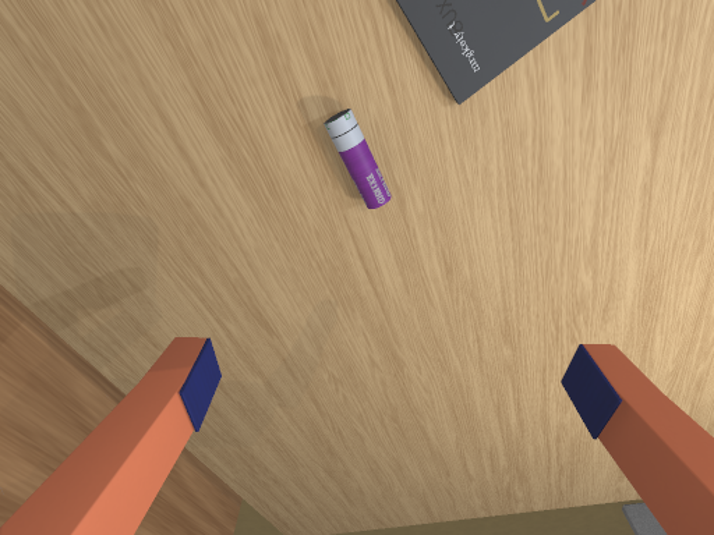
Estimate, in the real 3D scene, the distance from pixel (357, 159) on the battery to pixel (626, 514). 277.2 centimeters
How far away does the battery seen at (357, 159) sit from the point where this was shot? 24.6 centimeters
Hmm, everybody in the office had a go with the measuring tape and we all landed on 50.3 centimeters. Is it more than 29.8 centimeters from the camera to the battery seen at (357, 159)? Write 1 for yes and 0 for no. 1
